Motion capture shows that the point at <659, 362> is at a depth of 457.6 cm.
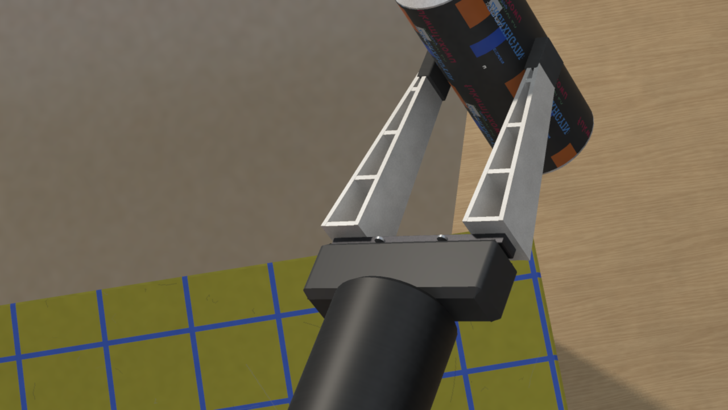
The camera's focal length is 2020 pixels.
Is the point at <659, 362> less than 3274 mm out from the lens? no
